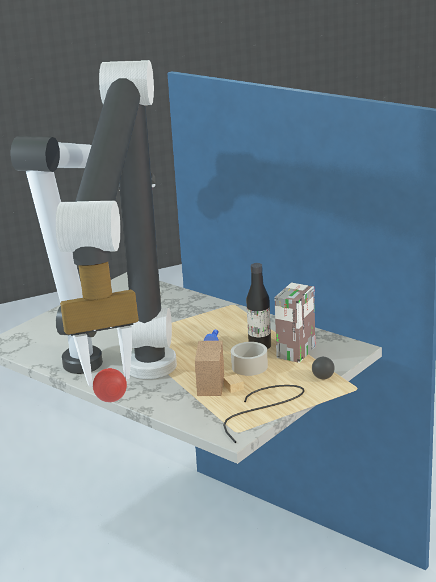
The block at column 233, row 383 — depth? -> 8.5 feet
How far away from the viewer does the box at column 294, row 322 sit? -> 8.8 feet
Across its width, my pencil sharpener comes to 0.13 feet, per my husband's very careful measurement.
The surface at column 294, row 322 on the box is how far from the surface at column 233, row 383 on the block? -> 0.7 feet
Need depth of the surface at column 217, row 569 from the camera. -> 11.1 feet
